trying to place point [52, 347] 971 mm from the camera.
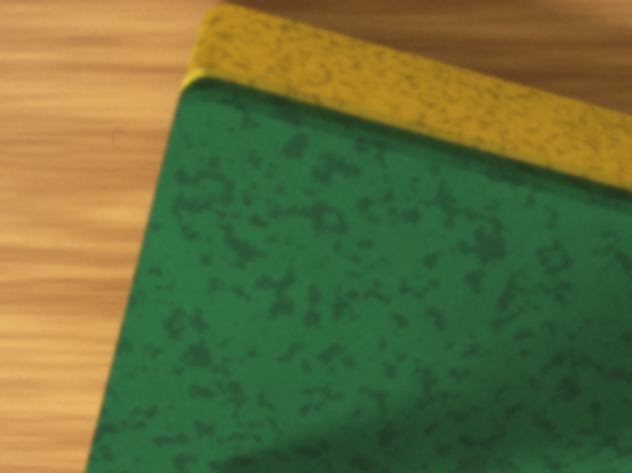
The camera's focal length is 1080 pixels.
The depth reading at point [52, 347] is 176 mm.
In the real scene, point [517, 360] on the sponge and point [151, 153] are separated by 61 mm, point to point.
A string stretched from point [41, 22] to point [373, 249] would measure 59 mm.
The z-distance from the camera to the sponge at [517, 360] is 136 mm.
